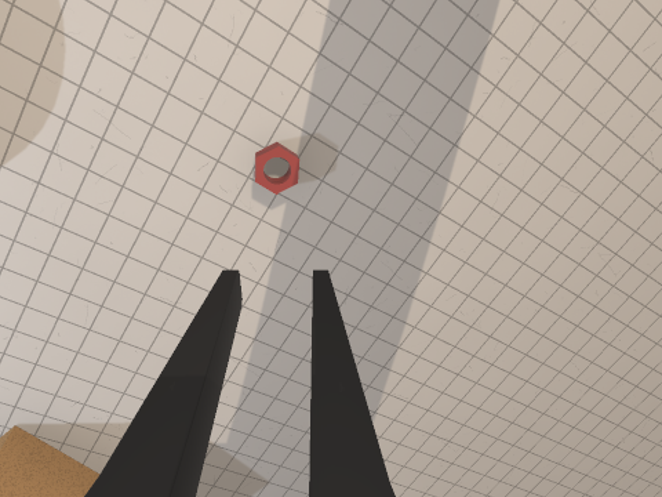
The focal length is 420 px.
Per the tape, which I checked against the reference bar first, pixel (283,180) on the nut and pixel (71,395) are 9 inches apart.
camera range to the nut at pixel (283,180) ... 10 inches
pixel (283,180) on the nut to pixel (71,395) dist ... 9 inches
